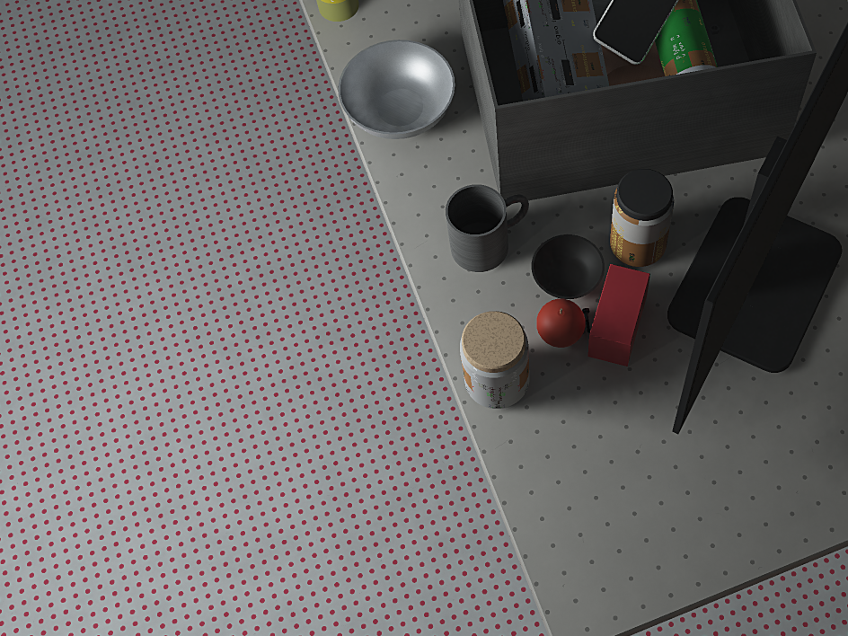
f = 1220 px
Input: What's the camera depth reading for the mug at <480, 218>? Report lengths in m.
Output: ~1.62 m
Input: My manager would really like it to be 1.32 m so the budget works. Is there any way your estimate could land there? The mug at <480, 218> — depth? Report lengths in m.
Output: ~1.62 m
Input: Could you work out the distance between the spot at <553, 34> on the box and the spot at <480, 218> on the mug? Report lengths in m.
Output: ~0.26 m
